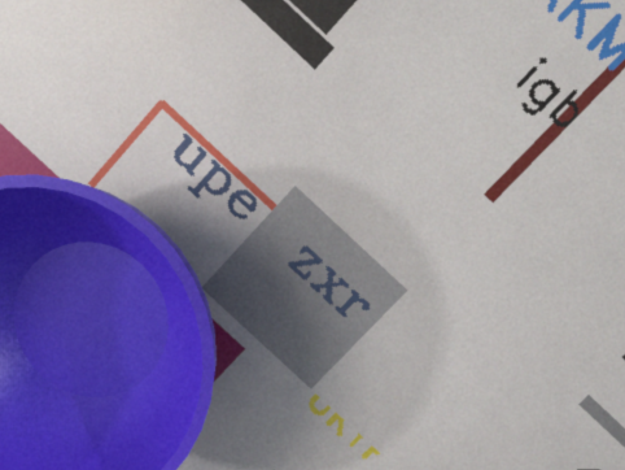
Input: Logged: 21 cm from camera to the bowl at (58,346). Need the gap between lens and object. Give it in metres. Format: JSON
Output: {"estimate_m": 0.21}
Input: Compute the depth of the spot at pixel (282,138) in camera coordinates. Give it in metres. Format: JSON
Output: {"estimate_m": 0.197}
